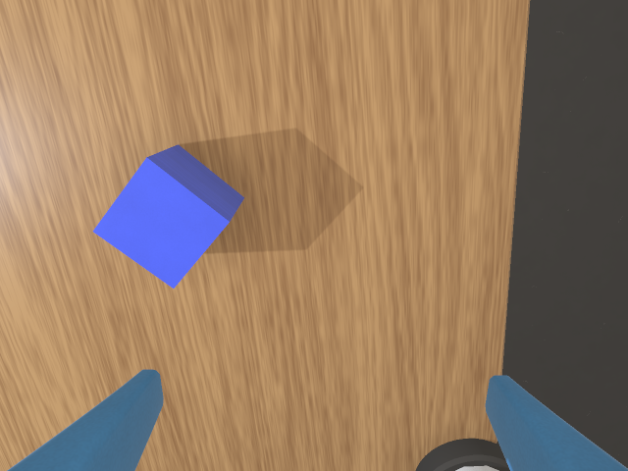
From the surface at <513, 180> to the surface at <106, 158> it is 27.2 cm.
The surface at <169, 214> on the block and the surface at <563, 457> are 20.3 cm apart.
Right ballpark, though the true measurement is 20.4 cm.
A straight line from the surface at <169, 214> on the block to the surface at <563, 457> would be 20.4 cm long.
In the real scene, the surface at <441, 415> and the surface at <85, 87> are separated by 36 cm, point to point.
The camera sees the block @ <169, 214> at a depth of 23 cm.
